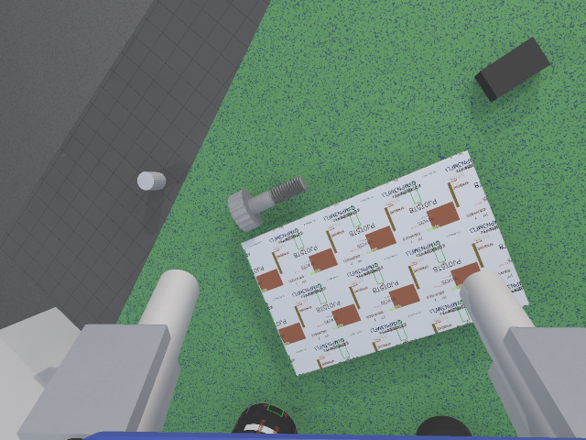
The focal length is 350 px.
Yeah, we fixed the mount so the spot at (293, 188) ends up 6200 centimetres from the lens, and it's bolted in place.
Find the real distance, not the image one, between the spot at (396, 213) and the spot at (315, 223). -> 7.1 centimetres
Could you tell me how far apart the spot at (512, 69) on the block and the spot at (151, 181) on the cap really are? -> 33.4 centimetres
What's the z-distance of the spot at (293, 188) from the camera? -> Roughly 32.1 centimetres. The 6200 centimetres figure must have the wrong number or unit.
